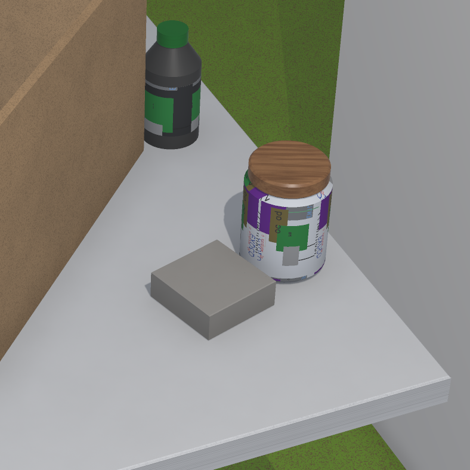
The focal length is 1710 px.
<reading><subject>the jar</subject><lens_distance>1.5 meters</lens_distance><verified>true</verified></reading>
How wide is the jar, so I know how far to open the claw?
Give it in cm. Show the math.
Depth: about 150.0 cm (as stated)
Endpoints: (242, 207), (329, 215)
Size in the image = sqrt((329 - 242)^2 + (215 - 207)^2) = 87 px
Physical size = depth * size in the image / focal length = 150.0 * 87 / 1710 = 7.6 cm
